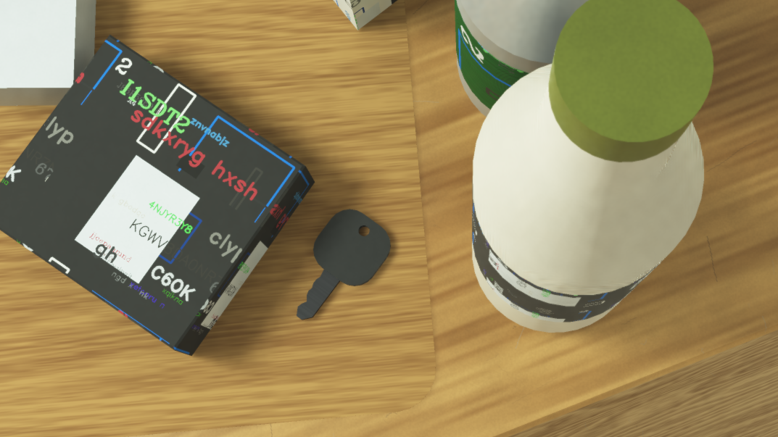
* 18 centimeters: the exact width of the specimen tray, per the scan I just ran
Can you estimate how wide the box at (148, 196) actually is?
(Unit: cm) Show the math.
Depth: about 45.2 cm
Opposite edges: (44, 123), (254, 267)
Size in pixels = sqrt((254 - 44)^2 + (267 - 123)^2) = 255 px
Focal length: about 1290 px
Real size = depth * size in pixels / focal length = 45.2 * 255 / 1290 = 8.9 cm
